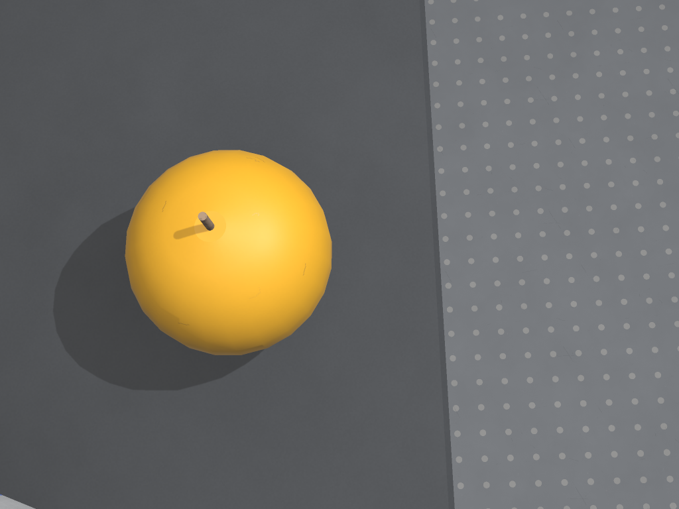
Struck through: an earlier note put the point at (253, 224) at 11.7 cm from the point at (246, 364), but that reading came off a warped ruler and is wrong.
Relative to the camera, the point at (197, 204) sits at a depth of 27.3 cm.
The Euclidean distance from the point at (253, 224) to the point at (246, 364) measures 6.7 cm.
